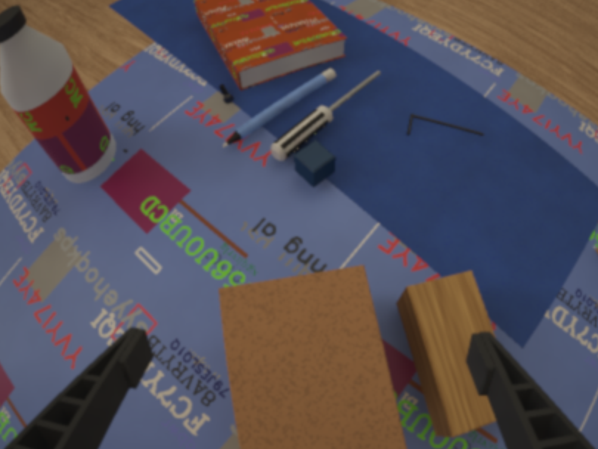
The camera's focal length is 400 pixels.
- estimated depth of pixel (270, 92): 39.4 cm
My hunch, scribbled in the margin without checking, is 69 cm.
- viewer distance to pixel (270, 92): 39.4 cm
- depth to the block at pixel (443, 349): 23.1 cm
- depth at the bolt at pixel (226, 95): 38.2 cm
